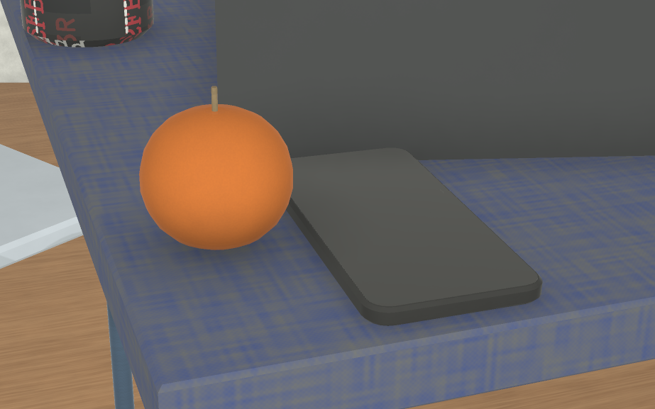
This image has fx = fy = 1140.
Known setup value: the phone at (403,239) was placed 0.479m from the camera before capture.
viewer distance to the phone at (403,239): 0.479m
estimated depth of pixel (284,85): 0.56m
